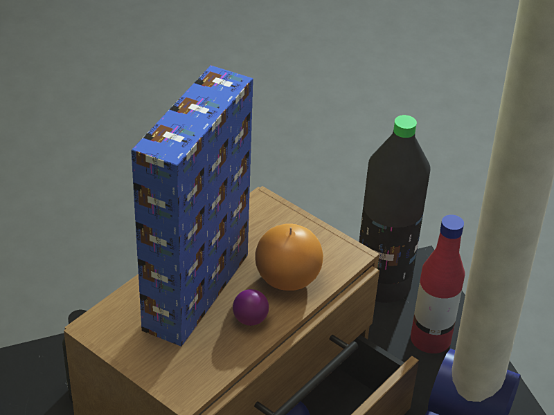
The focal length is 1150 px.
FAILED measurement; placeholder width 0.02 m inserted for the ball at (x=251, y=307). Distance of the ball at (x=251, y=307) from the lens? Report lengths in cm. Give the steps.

Actual span ≈ 4.2 cm
Endpoints: (233, 307), (268, 307)
Apparent span = 268 - 233 = 35 px
Distance from the camera = focal length * actual span / apparent span = 1150 * 4.2 / 35 = 138.0 cm
